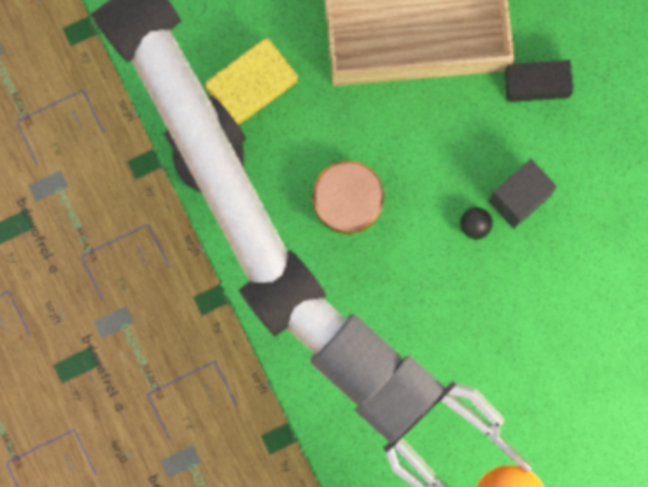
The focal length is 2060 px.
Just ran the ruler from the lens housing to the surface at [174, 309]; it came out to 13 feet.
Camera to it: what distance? 13 feet
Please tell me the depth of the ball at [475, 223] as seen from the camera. 10.2 feet
